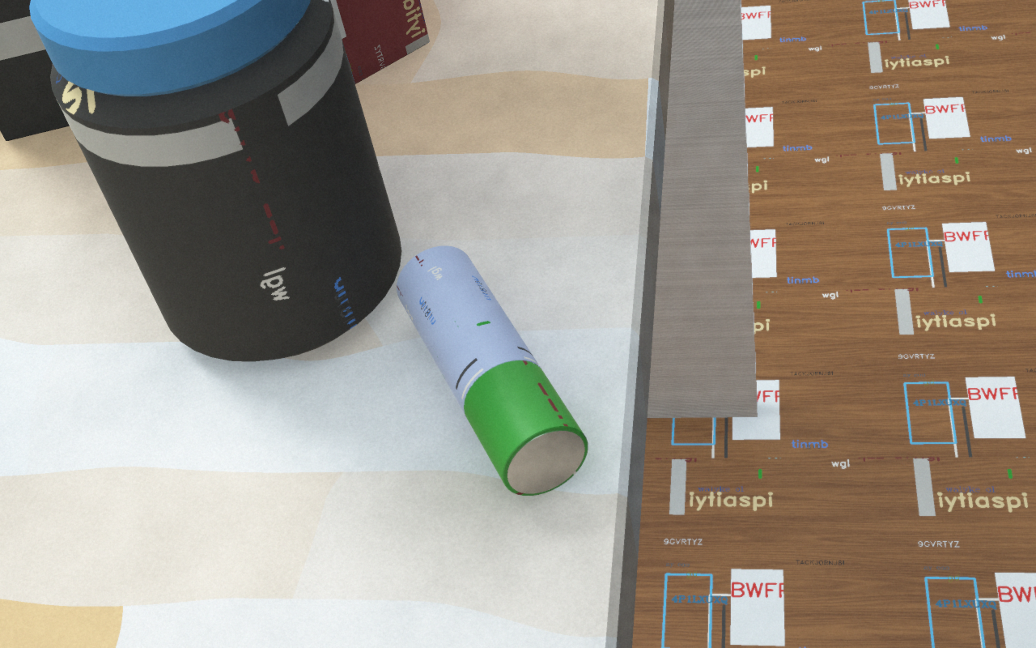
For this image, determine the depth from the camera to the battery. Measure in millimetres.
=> Approximately 303 millimeters.
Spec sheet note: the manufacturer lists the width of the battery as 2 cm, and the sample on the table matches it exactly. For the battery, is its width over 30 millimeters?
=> no
